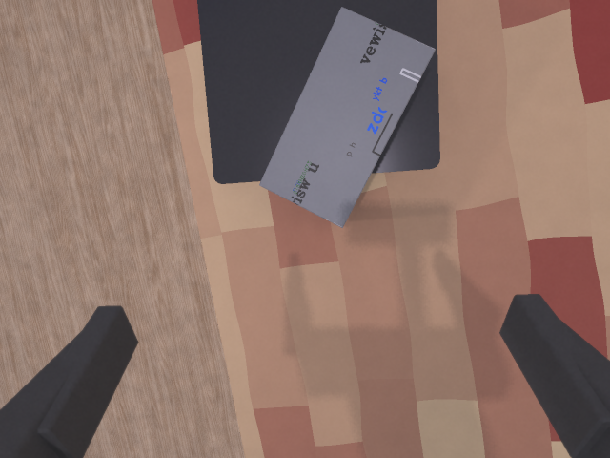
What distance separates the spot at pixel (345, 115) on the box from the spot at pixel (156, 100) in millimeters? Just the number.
1203
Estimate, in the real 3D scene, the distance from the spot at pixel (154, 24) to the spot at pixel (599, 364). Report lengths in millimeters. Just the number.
1515
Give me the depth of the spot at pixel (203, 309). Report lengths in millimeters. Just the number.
1345
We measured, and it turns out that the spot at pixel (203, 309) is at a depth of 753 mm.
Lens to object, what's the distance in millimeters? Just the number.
753
